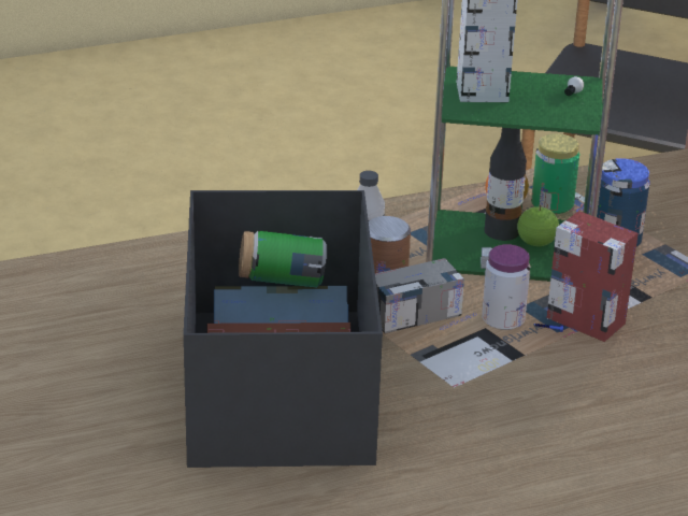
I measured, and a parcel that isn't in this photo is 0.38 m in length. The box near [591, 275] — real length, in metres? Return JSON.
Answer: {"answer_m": 0.18}
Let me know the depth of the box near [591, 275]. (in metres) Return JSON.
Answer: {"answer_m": 2.57}
